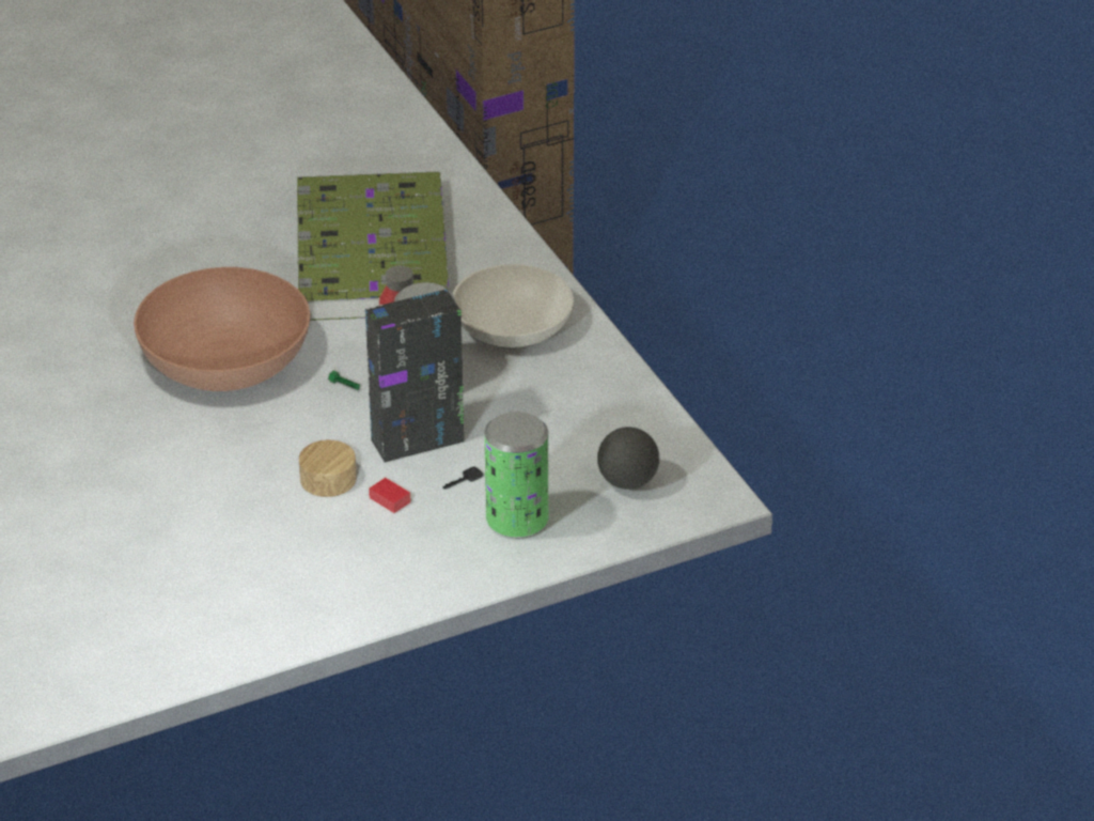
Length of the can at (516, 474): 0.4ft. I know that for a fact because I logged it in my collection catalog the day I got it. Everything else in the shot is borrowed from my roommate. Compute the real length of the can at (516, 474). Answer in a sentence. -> I'll go with the given 0.4ft.
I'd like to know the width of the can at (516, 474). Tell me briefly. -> 0.2ft
